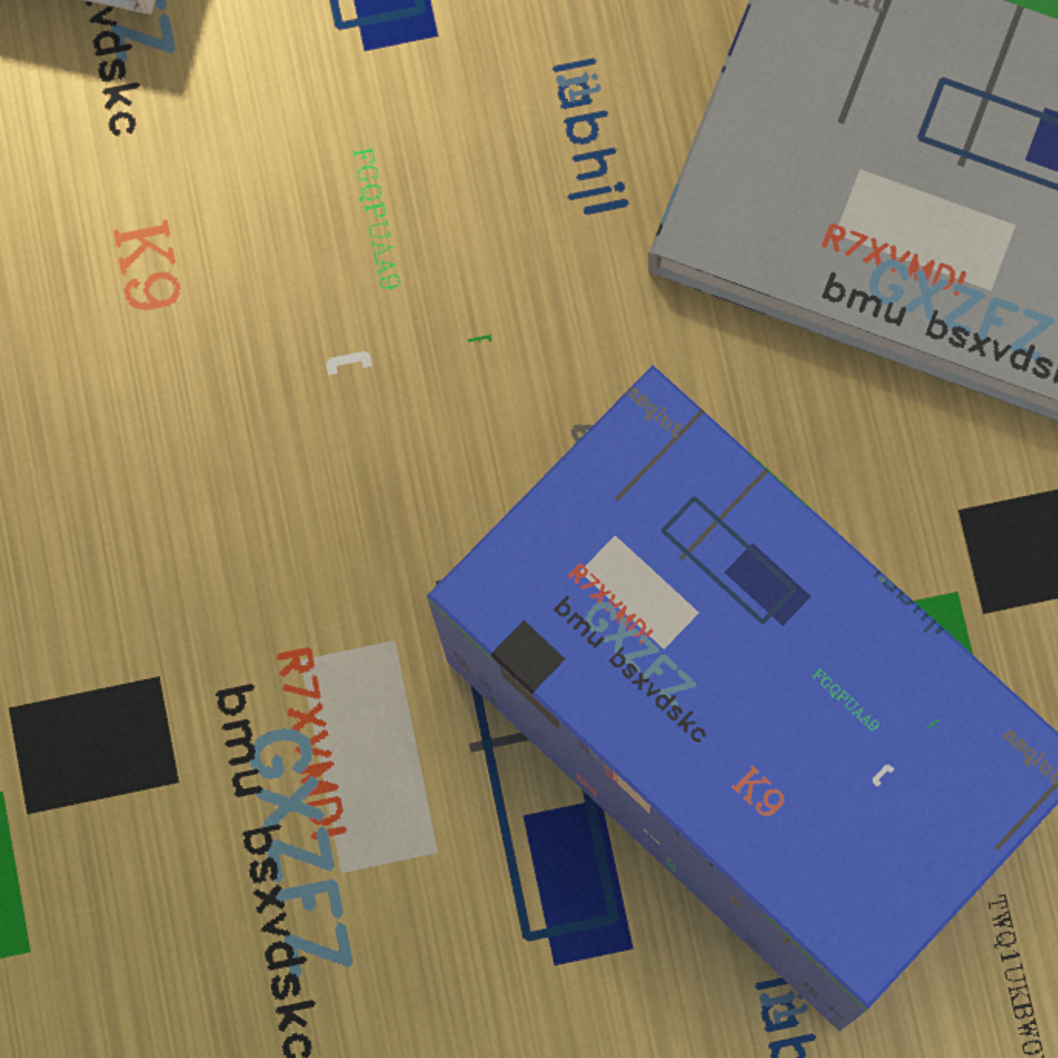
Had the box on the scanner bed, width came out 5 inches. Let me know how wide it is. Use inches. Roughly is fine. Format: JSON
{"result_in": 5}
